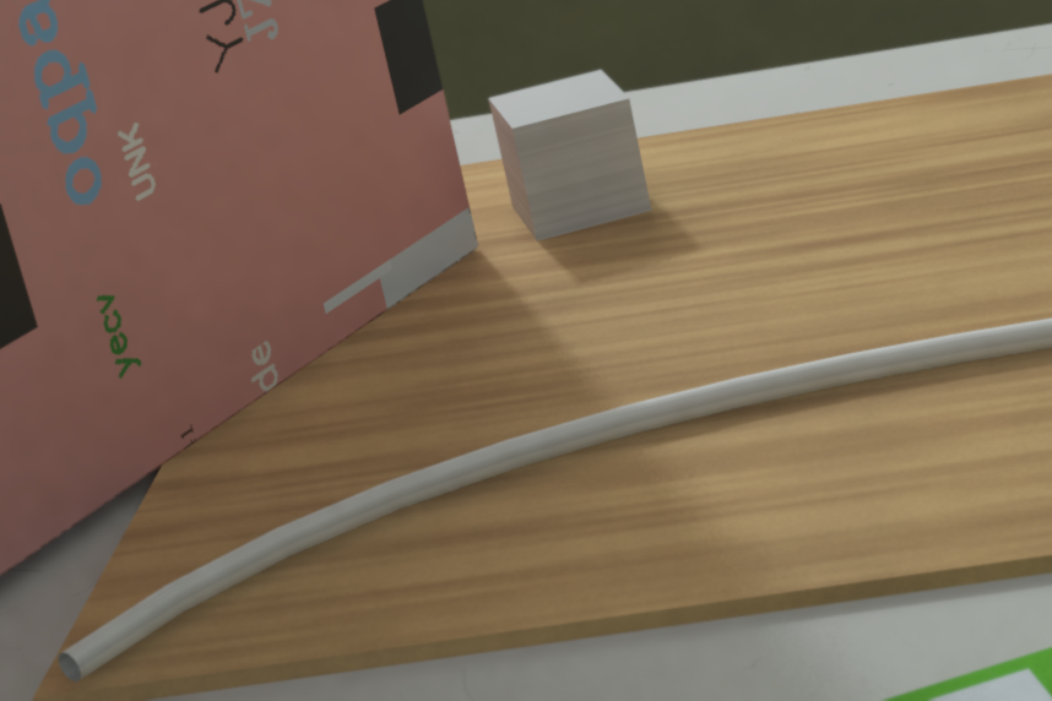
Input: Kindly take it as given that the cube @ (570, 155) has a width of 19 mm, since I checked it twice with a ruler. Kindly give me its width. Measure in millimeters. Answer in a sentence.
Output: No need to estimate: it's 19 mm.
